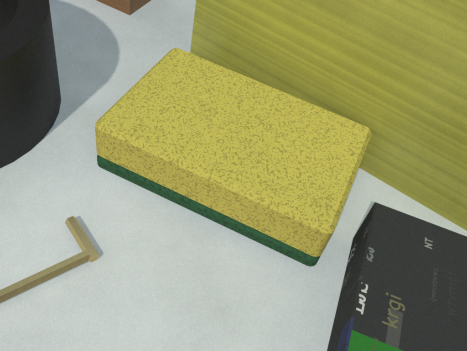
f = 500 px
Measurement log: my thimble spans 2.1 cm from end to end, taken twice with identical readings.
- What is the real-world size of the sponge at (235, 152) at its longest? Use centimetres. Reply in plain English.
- That's around 9.8 cm.
